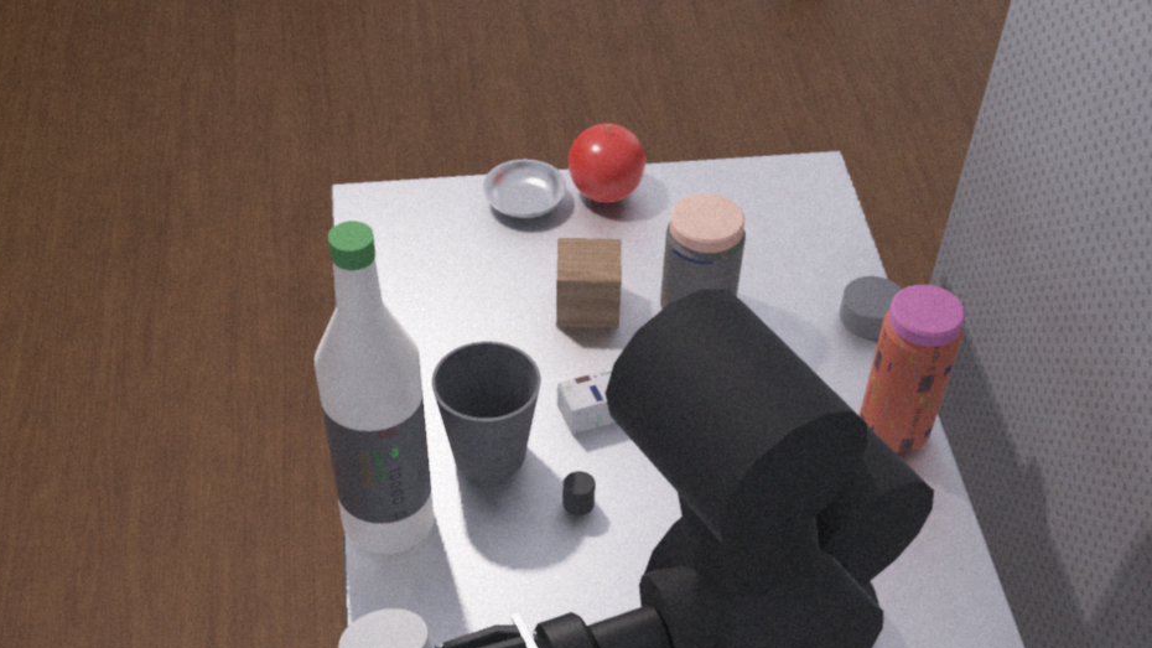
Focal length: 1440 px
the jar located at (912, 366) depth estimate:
1.149 m.
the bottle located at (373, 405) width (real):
0.072 m.
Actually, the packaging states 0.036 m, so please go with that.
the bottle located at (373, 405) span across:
0.036 m.
